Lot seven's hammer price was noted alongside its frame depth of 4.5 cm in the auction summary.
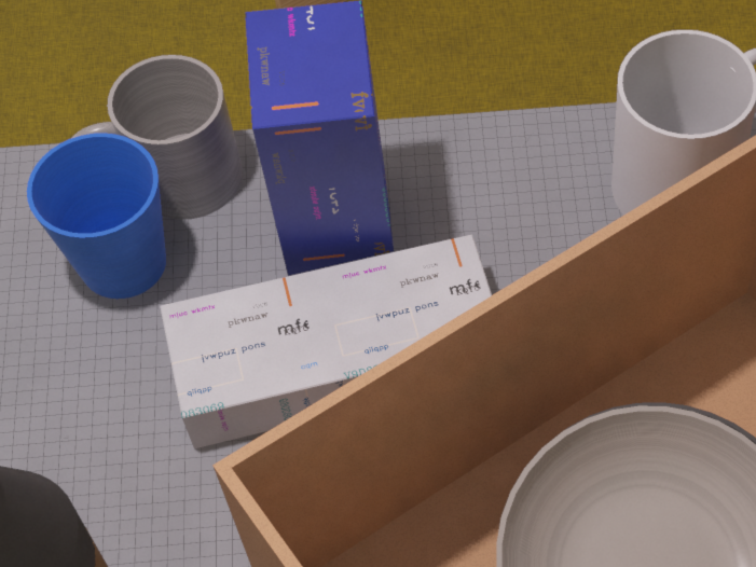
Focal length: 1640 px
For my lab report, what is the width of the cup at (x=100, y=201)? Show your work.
Depth ≈ 103.2 cm
Endpoints: (59, 249), (158, 175)
Size in the image = √((158 − 59)² + (249 − 175)²) = 124 px
Actual size = depth × size in the image ÷ focal length = 103.2 × 124 ÷ 1640 = 7.8 cm
